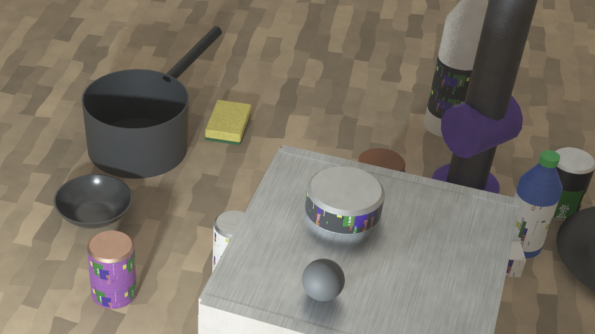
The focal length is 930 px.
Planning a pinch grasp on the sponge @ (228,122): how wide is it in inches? 2.9
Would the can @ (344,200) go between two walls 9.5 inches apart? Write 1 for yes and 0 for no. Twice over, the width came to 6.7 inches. 1
